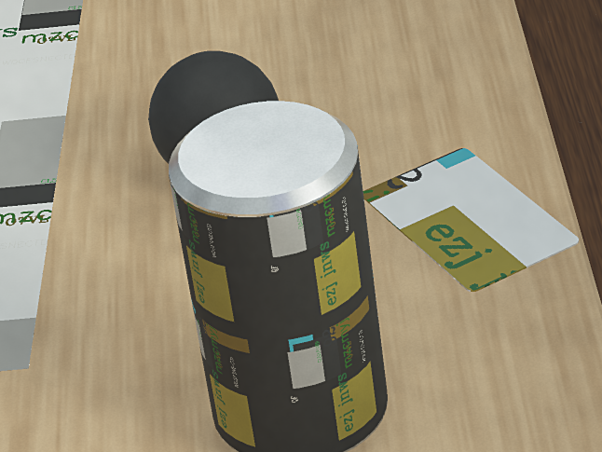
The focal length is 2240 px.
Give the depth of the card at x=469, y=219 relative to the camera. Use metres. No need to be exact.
Approximately 0.93 metres.

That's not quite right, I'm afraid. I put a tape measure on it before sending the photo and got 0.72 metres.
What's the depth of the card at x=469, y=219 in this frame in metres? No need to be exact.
0.72 metres.

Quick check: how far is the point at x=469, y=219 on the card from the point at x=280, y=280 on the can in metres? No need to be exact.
Approximately 0.14 metres.

